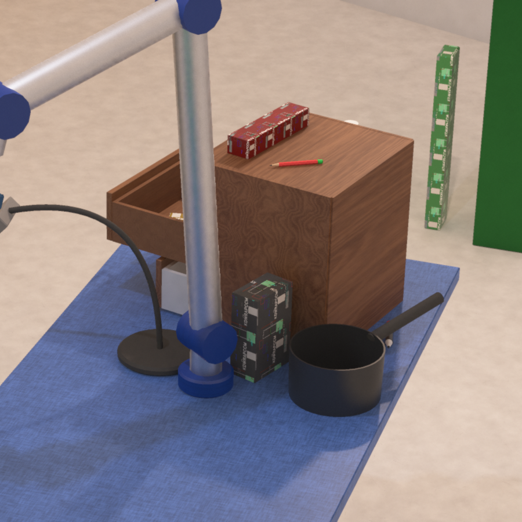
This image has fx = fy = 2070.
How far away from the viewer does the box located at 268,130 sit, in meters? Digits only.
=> 3.8
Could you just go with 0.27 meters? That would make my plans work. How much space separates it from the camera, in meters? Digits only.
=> 3.8
